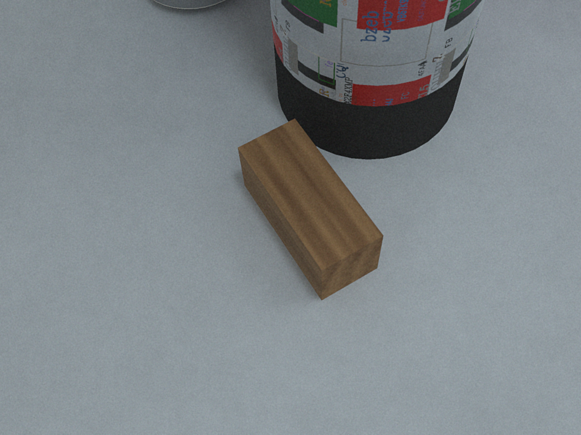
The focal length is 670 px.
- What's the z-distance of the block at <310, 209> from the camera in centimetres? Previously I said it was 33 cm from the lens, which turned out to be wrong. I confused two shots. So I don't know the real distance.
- 26.6 cm
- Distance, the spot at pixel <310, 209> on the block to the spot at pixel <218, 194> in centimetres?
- 5.8 cm
